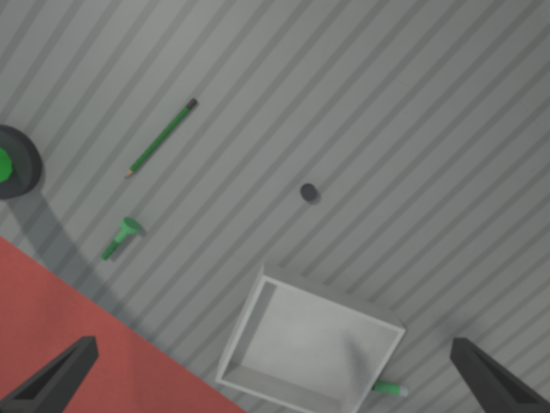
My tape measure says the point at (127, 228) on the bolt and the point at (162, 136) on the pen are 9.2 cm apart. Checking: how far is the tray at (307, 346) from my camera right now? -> Roughly 34.8 cm
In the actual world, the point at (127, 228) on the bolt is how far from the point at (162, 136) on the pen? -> 9.2 cm
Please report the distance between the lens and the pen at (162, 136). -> Roughly 28.6 cm
